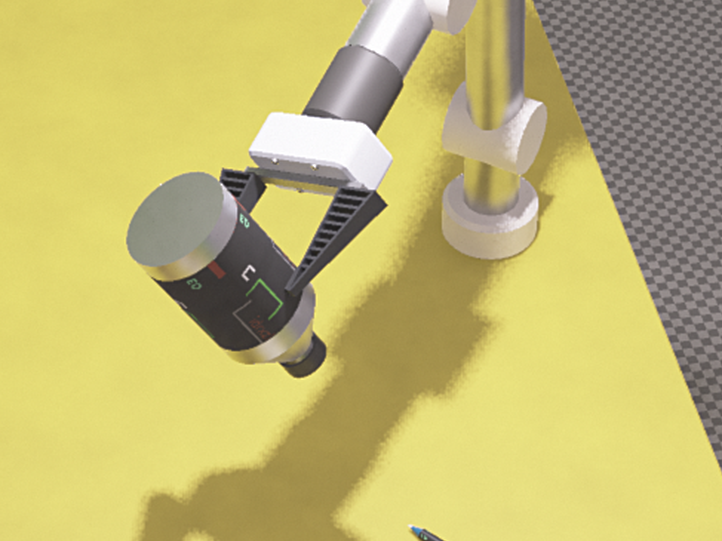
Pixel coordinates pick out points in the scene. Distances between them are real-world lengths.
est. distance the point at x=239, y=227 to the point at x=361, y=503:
0.4 metres
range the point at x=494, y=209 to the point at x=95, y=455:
0.4 metres
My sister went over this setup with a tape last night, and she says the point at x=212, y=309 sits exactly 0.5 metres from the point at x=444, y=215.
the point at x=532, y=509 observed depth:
1.9 metres
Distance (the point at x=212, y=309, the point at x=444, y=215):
0.5 metres
